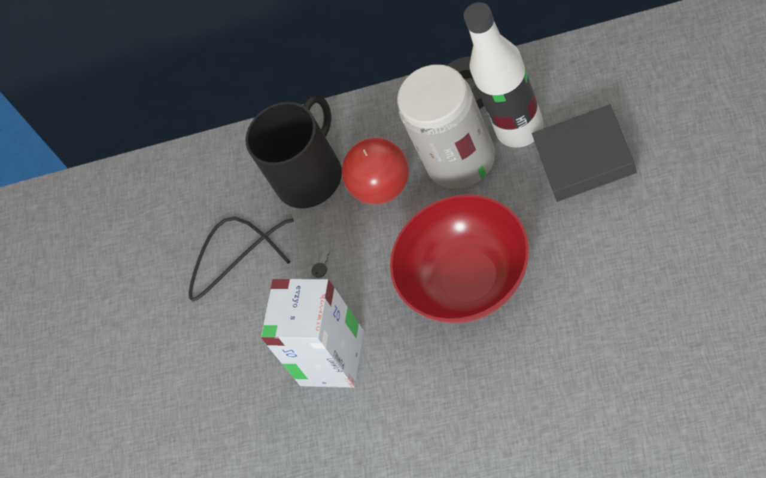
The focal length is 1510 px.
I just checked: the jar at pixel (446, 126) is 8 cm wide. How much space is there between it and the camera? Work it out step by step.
Real span = 8.0 cm, as given
Opposite edges: (413, 143), (479, 110)
Apparent span = sqrt((479 - 413)**2 + (143 - 110)**2) = 74 px
Distance = focal length * real span / apparent span = 1510 * 8.0 / 74 = 163.2 cm
